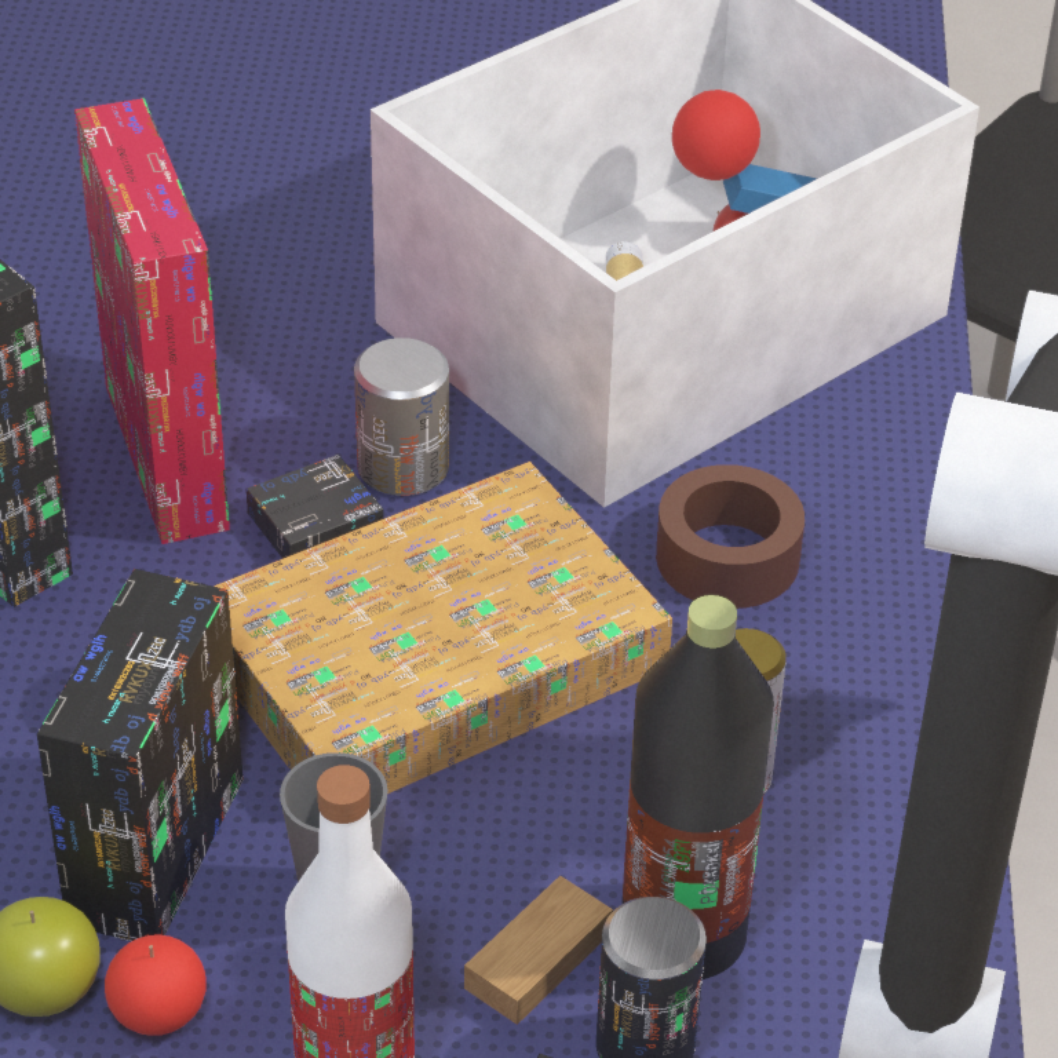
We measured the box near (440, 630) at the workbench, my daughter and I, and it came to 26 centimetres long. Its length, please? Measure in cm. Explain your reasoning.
Physical size = 26.0 cm (as stated)
Answer: 26.0 cm
